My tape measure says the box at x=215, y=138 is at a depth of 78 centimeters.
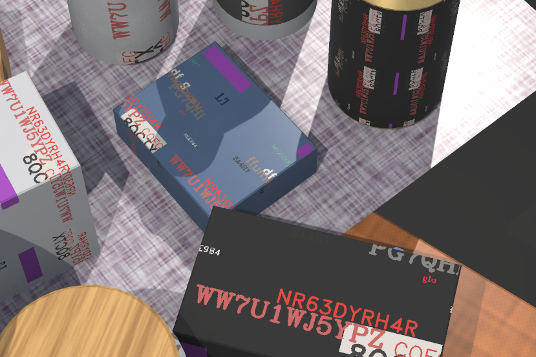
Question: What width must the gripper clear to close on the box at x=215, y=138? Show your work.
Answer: Distance ≈ 78.0 cm (your figure)
Edge pixels: (161, 77), (272, 203)
Apparent size = √((272 - 161)² + (203 - 77)²) = 168 px
Focal length ≈ 1450 px
True size = distance × apparent size / focal length = 78.0 × 168 / 1450 = 9.0 cm
